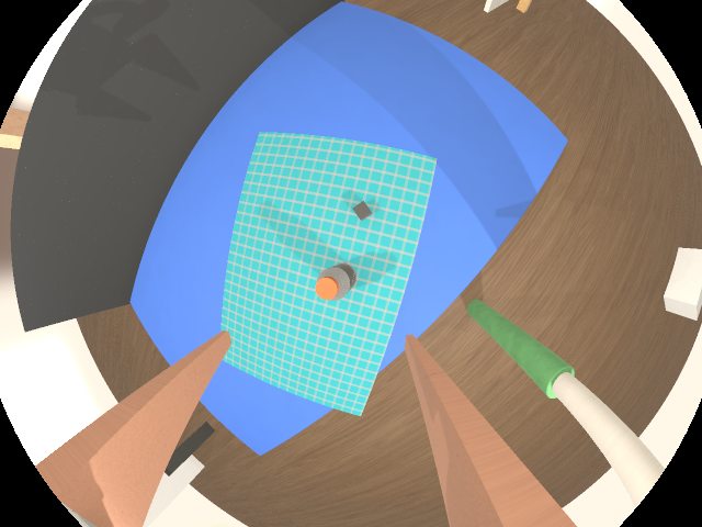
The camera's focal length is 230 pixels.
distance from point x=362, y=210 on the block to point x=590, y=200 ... 58.7 in
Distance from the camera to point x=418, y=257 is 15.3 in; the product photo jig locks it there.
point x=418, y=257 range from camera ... 15.3 in
